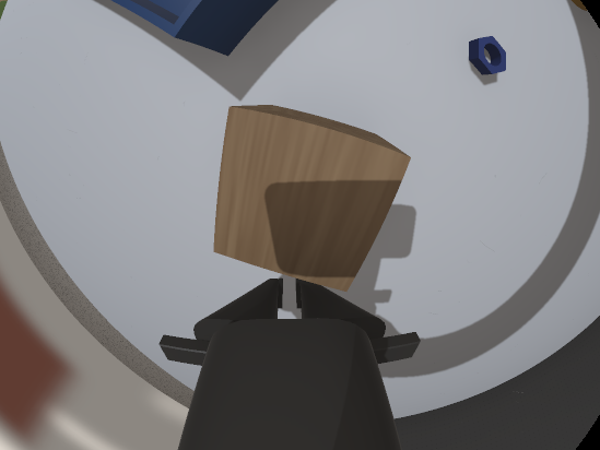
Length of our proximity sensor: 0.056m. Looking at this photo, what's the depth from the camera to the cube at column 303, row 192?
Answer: 0.069m.
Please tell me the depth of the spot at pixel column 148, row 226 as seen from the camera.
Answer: 0.155m.
